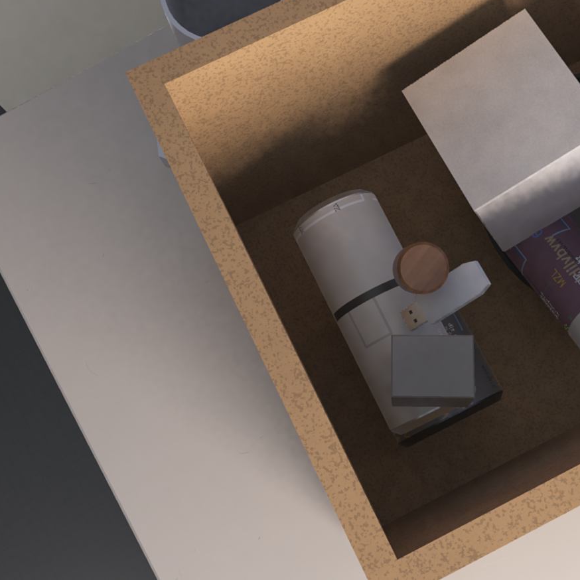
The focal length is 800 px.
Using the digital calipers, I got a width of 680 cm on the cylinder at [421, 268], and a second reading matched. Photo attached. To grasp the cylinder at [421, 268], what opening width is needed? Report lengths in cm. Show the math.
680 cm can't be right, so I'll go by the picture.
Distance from the camera: about 39.5 cm
Endpoints: (393, 267), (448, 267)
Size in pixels = 448 - 393 = 55 px
Physical size = distance from the camera * size in pixels / focal length = 39.5 * 55 / 800 = 2.7 cm
